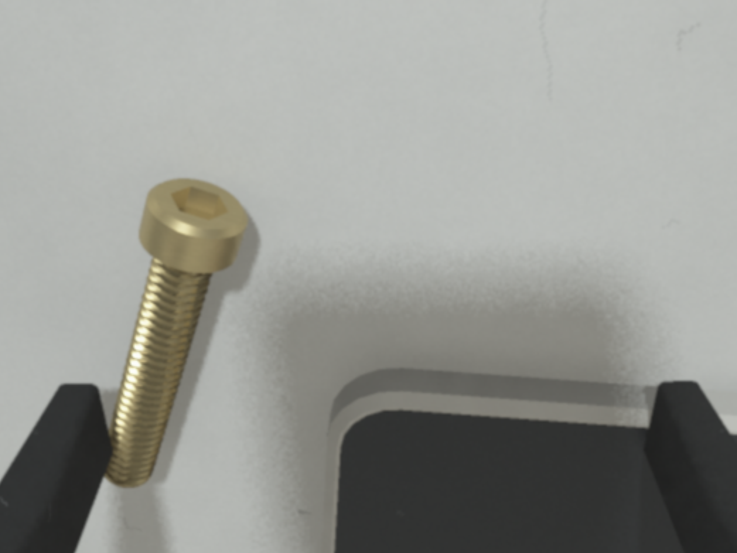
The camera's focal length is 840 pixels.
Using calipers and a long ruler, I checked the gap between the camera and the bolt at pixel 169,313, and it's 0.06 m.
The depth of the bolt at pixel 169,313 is 0.06 m.
